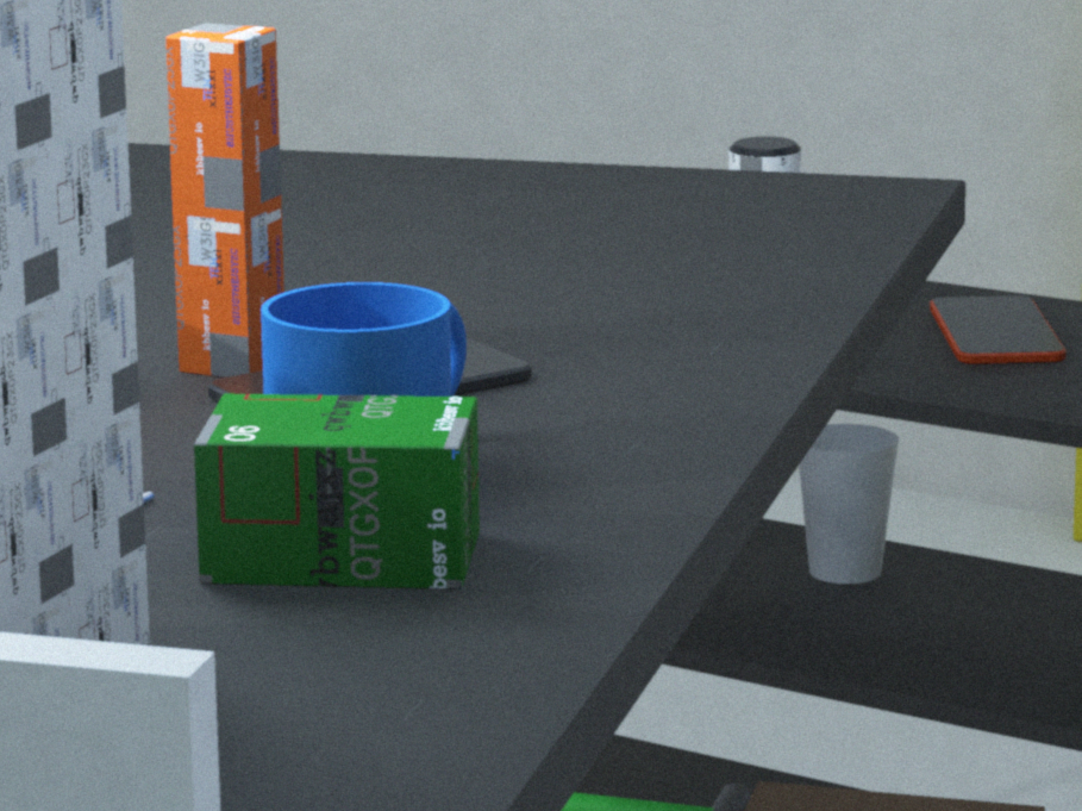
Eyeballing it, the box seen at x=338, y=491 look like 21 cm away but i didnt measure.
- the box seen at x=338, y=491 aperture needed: 12 cm.
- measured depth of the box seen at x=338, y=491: 158 cm.
